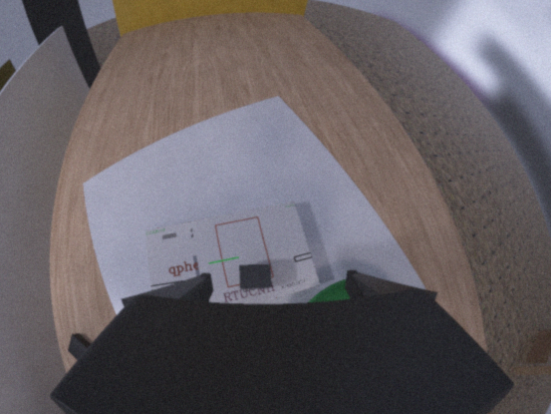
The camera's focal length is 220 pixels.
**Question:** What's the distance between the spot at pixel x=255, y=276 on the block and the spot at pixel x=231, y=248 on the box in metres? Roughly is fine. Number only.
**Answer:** 0.05

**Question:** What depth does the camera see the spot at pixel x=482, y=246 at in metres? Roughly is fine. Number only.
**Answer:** 1.09

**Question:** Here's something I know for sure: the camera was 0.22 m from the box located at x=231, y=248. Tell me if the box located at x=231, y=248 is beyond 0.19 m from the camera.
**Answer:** Yes.

